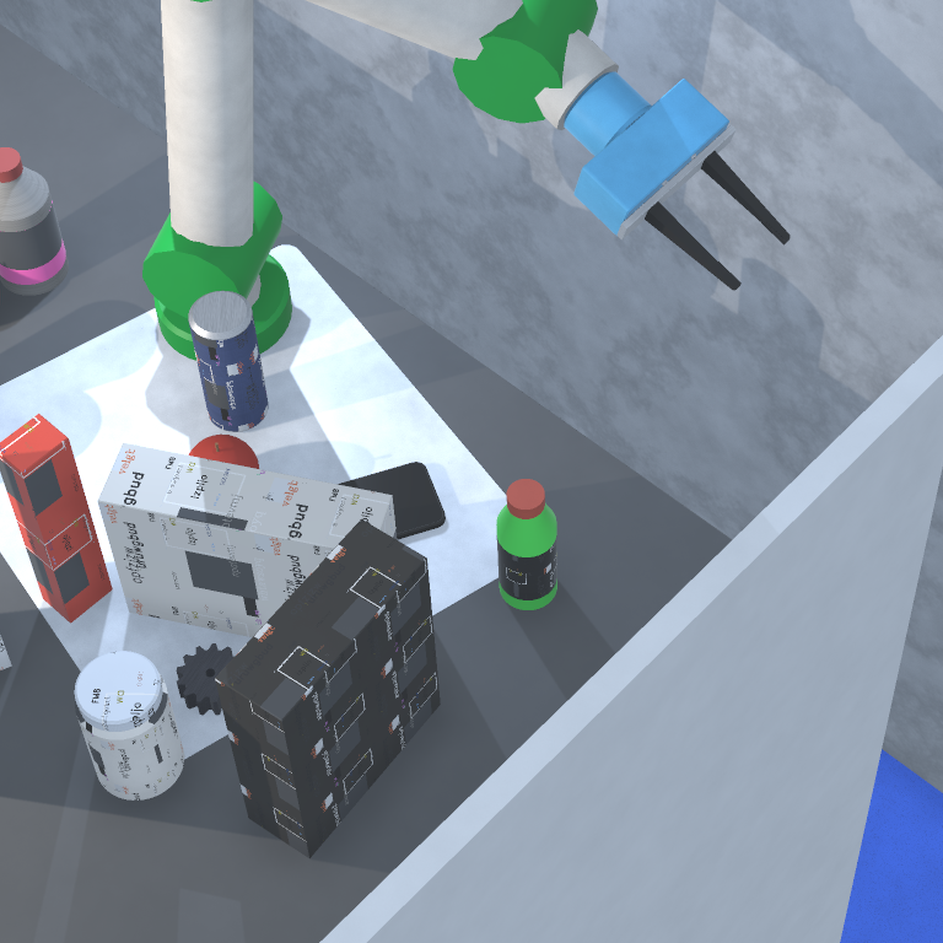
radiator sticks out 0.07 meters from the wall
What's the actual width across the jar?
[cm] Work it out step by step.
Depth ≈ 174.2 cm
Edge pixels: (85, 740), (172, 711)
Apparent size = √((172 − 85)² + (740 − 711)²) = 92 px
Focal length ≈ 2330 px
True size = depth × apparent size ÷ focal length = 174.2 × 92 ÷ 2330 = 6.9 cm
